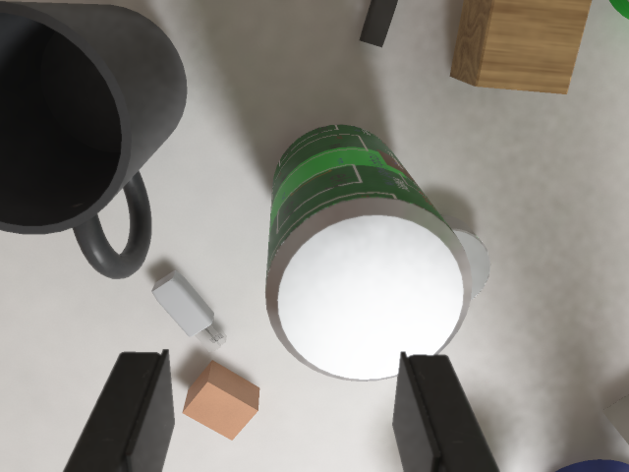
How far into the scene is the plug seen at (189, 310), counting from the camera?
Around 29.4 centimetres.
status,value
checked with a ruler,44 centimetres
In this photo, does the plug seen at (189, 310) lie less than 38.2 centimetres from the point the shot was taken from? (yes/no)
no
